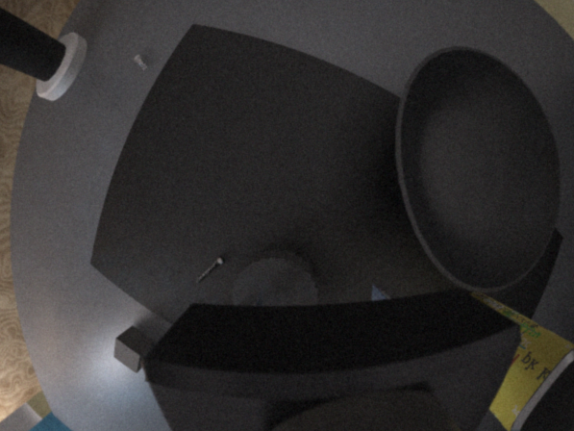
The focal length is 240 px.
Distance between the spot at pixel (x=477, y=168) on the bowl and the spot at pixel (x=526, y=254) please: The 3D distance between the spot at pixel (x=477, y=168) on the bowl and the spot at pixel (x=526, y=254) comes to 8.3 cm.
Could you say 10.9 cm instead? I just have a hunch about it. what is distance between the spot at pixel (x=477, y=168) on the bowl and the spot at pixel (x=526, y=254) The segment joining the spot at pixel (x=477, y=168) on the bowl and the spot at pixel (x=526, y=254) has a length of 8.3 cm.
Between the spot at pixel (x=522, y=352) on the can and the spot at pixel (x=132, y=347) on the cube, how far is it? The segment joining the spot at pixel (x=132, y=347) on the cube and the spot at pixel (x=522, y=352) on the can has a length of 28.6 cm.
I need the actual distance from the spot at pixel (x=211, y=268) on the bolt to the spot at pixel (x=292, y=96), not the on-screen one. The distance from the spot at pixel (x=211, y=268) on the bolt to the spot at pixel (x=292, y=96) is 14.1 cm.
